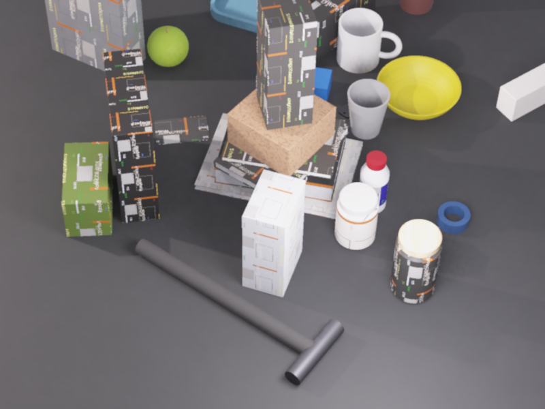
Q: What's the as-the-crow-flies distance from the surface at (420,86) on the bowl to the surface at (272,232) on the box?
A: 1.7ft.
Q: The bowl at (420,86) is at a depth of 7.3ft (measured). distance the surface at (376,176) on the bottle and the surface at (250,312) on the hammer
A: 0.9ft.
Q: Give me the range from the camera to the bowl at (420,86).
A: 7.3ft.
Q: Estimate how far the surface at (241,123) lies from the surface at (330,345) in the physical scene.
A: 1.2ft.
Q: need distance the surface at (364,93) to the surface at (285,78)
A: 0.9ft.
